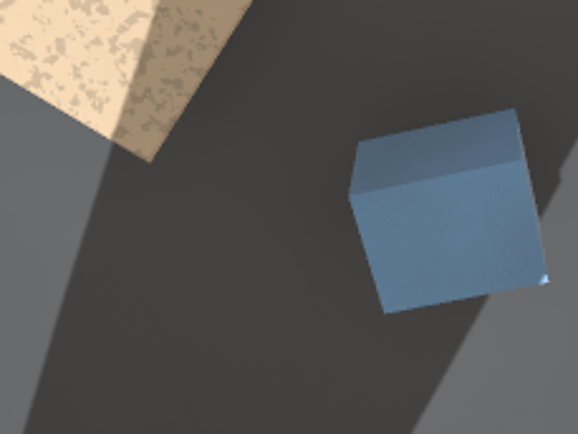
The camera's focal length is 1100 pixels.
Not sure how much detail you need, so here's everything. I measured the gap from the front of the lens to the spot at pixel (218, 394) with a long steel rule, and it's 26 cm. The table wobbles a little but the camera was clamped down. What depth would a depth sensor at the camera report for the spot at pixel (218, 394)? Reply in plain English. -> The distance between the lens and the spot at pixel (218, 394) is 26 cm.
